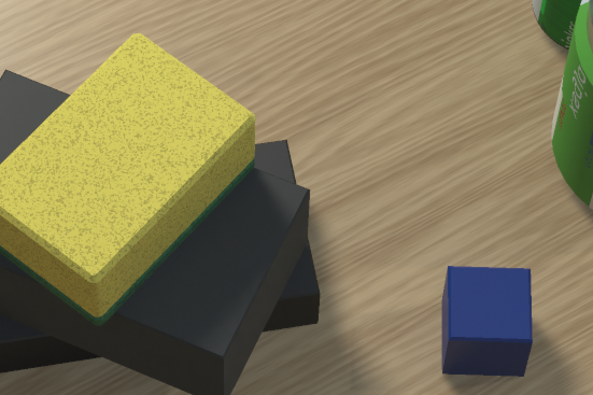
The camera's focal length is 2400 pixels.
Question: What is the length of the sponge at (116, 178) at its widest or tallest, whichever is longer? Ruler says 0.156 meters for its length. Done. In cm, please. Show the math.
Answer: True size ≈ 15.6 cm, as given
Answer: 15.6 cm
